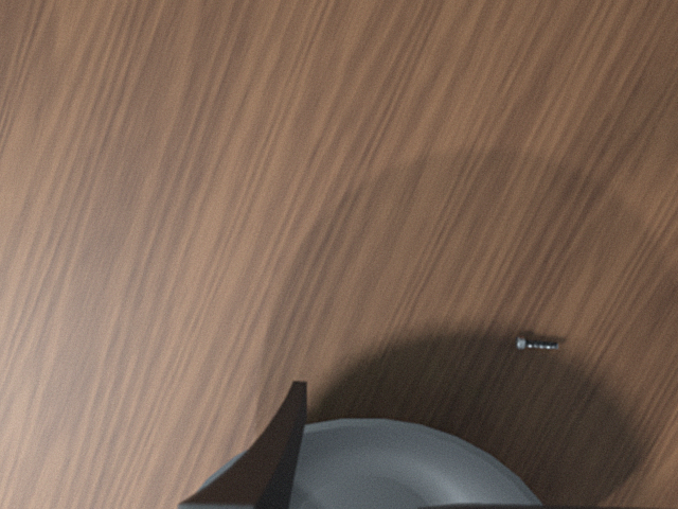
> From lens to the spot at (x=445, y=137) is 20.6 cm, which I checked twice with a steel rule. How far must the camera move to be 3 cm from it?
17.6 cm
